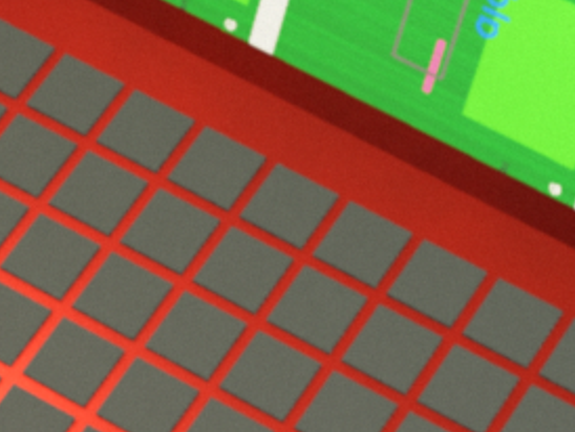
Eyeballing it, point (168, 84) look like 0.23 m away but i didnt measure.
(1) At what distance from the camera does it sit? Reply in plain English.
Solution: The camera is separated from point (168, 84) by 0.706 m.
